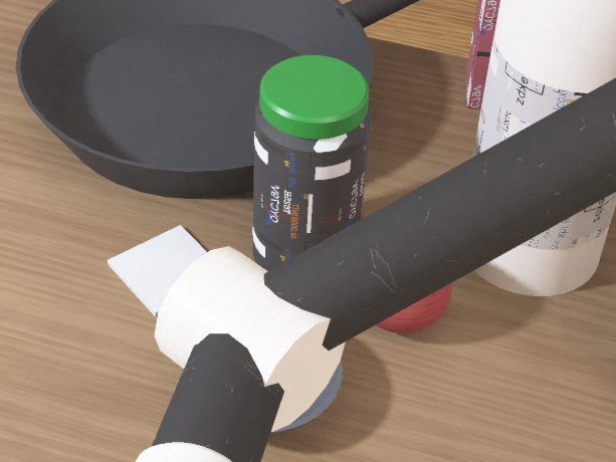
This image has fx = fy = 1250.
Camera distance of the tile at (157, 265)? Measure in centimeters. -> The camera is 75.4 cm from the tile at (157, 265).
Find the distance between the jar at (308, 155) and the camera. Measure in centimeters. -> Looks like 67 cm.
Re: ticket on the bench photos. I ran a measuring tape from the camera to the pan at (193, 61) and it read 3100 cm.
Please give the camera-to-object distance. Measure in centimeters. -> 3100 cm can't be right. It looks like about 90.1 cm.
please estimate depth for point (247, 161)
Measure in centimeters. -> Close to 82.5 cm.
